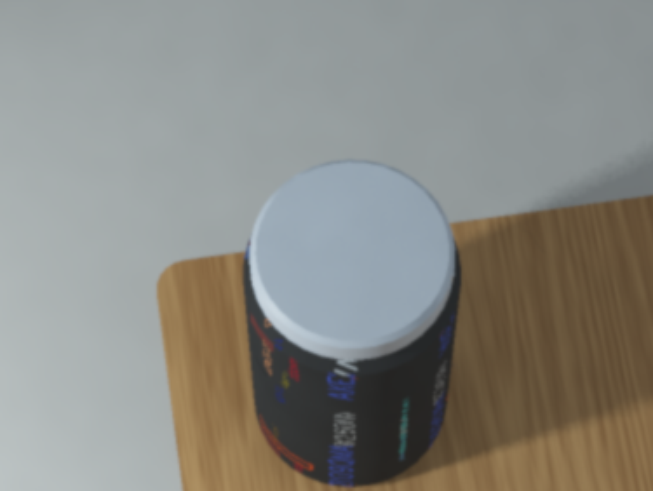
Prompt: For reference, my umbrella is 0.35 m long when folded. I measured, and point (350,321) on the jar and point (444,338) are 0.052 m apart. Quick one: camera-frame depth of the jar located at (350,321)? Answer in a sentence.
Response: In camera coordinates, the jar located at (350,321) has a depth of 0.939 m.

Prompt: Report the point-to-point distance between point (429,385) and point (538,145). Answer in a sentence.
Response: Taking depth into account, point (429,385) and point (538,145) are 0.19 m apart.

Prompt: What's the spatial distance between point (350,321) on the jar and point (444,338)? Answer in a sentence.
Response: The straight-line distance between point (350,321) on the jar and point (444,338) is 0.052 m.

